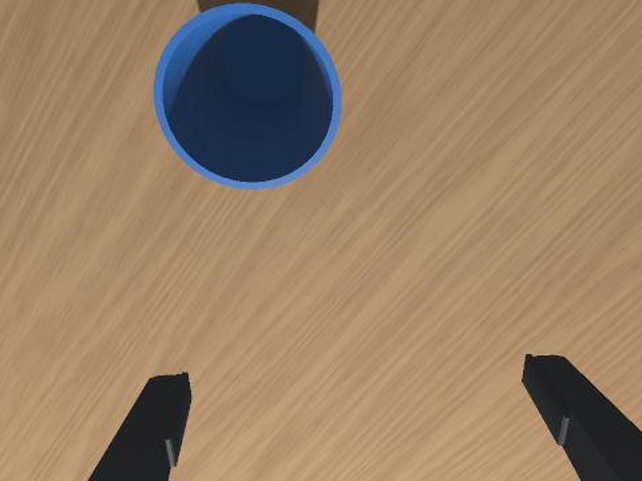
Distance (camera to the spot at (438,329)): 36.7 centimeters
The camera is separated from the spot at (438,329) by 36.7 centimeters.
